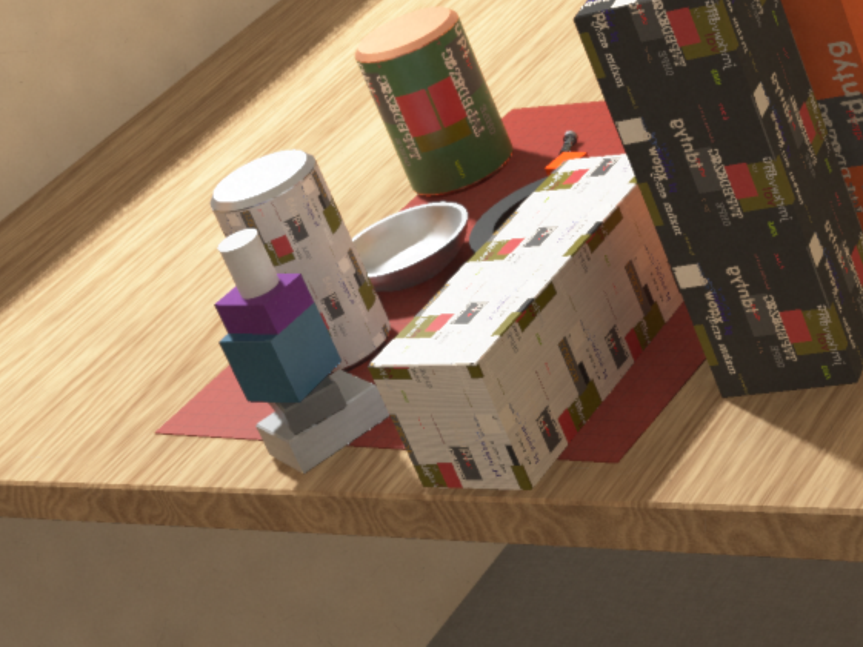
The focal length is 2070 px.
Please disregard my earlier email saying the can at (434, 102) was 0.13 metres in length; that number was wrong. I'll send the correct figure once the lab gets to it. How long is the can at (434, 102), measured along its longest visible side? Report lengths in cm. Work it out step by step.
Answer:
Depth ≈ 137.9 cm
Edges: (398, 17), (471, 188)
Apparent span = sqrt((471 - 398)^2 + (188 - 17)^2) = 186 px
Physical span = depth * apparent span / focal length = 137.9 * 186 / 2070 = 12.4 cm
